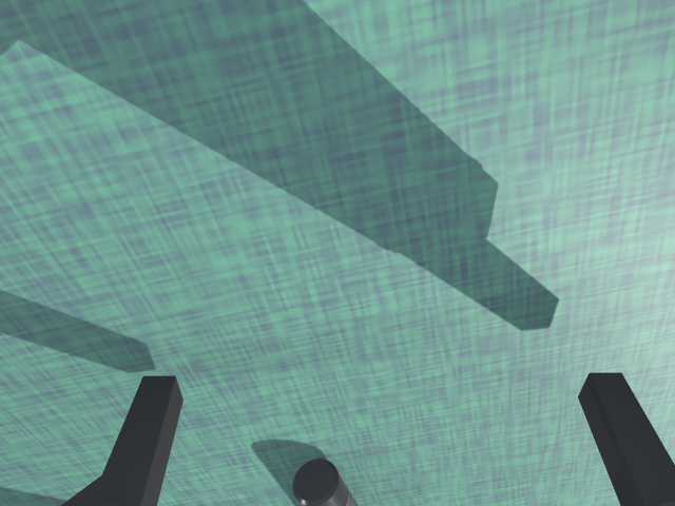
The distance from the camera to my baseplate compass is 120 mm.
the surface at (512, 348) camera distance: 149 mm.
